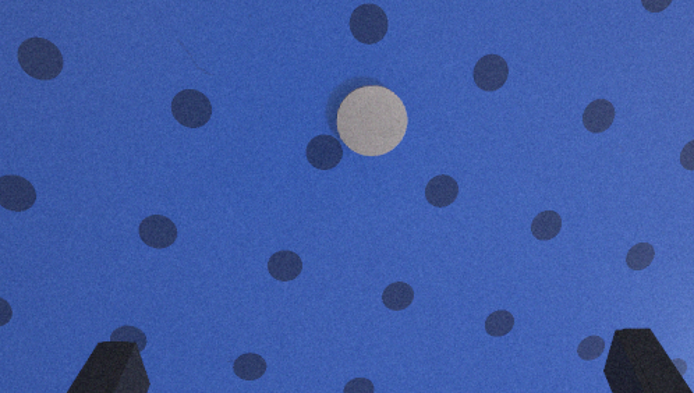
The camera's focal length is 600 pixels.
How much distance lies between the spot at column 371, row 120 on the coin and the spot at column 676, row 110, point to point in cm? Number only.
9.7
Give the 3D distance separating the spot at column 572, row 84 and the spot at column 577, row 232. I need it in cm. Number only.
4.9
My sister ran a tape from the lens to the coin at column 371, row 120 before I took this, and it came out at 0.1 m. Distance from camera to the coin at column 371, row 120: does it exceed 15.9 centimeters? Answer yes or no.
No
